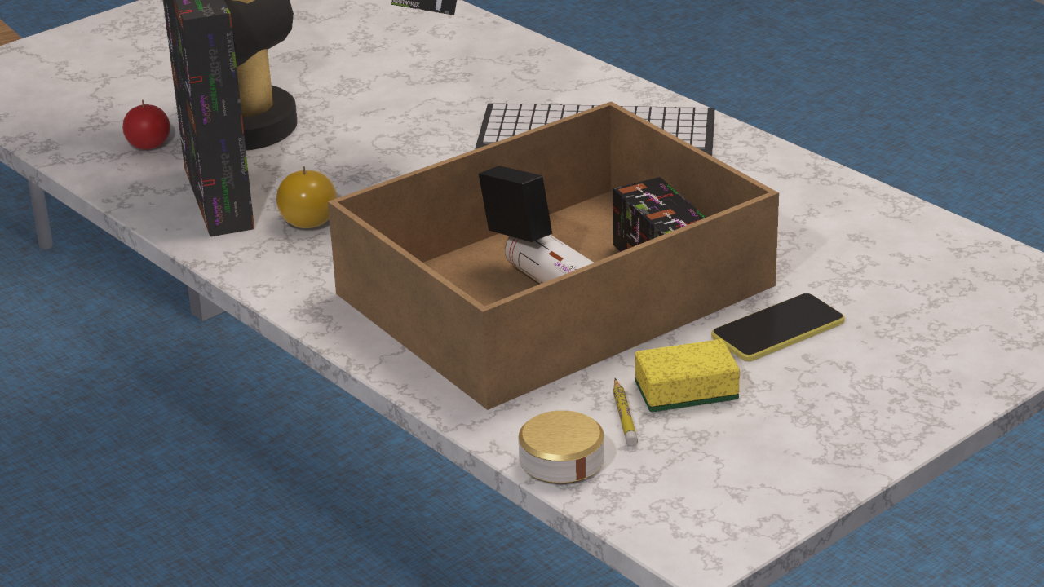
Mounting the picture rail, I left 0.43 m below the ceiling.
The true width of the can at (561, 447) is 0.08 m.
